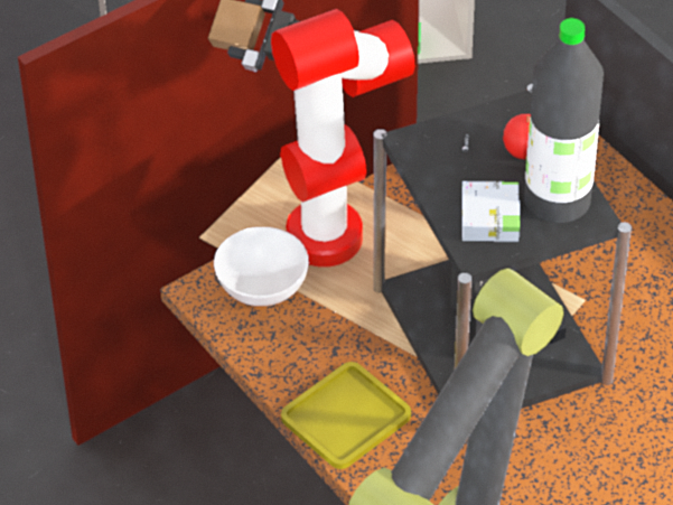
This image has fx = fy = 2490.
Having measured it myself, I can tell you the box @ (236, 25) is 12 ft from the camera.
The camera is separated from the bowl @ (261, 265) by 11.9 ft.
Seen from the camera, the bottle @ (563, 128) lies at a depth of 10.2 ft.
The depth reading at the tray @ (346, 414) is 11.3 ft.
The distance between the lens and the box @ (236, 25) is 12 ft.
